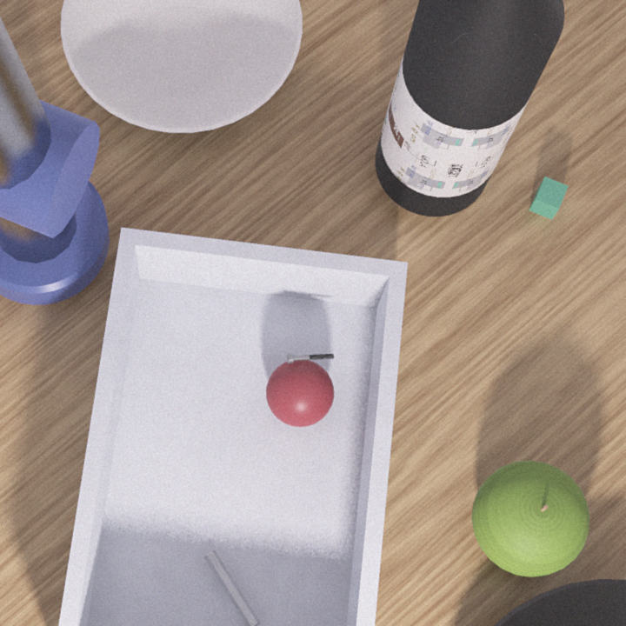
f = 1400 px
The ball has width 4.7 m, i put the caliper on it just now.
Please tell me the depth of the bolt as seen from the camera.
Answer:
97.7 cm
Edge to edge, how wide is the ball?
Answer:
4.7 m can't be right. It looks like about 4.7 cm.
